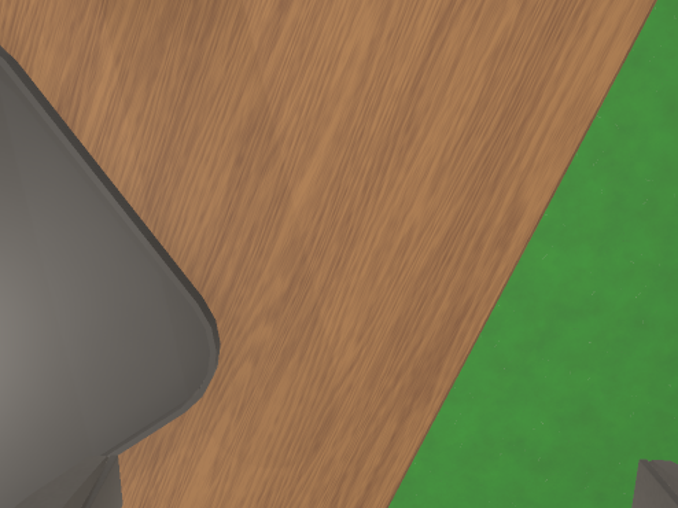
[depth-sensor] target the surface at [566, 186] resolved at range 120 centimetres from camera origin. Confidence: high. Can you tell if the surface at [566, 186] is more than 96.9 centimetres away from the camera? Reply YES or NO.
YES
